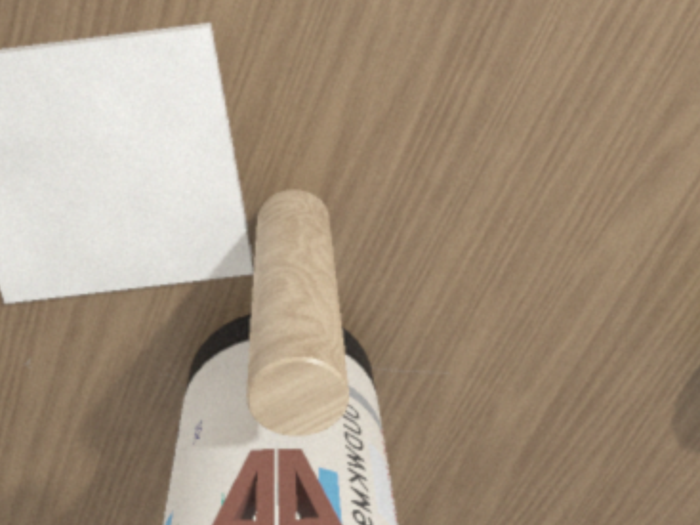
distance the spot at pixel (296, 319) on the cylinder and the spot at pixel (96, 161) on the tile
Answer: Approximately 8.9 centimeters
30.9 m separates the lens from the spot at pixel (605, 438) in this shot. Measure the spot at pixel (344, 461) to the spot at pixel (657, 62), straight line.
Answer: Approximately 15 centimeters
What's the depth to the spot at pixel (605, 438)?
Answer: About 30.9 centimeters, going by the photo. Is 30.9 m a typo?
